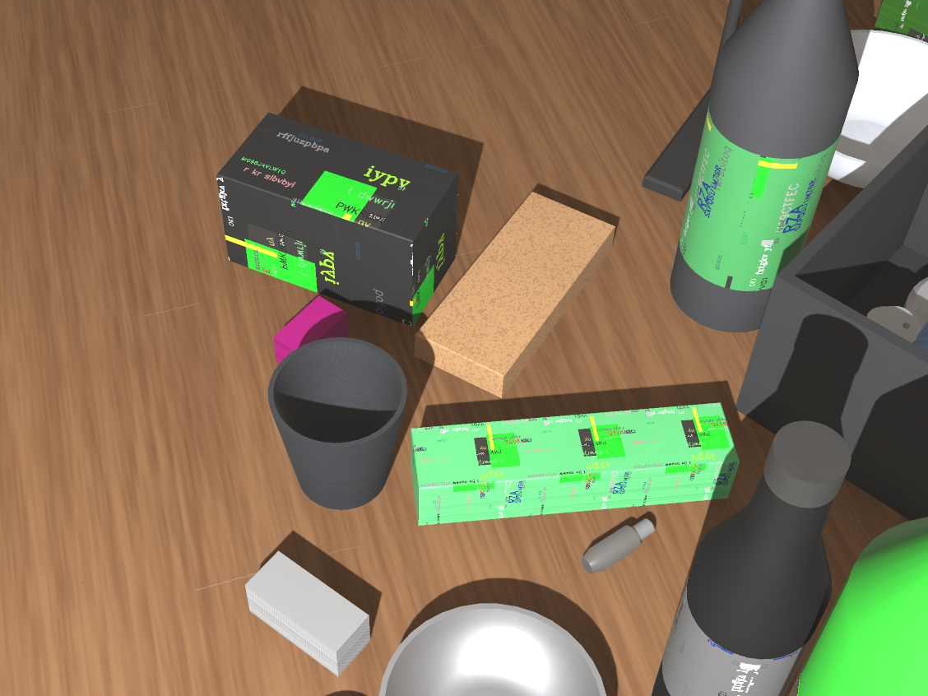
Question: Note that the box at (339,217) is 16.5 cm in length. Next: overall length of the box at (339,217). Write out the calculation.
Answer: Actual size = 16.5 cm (given)
Answer: 16.5 cm
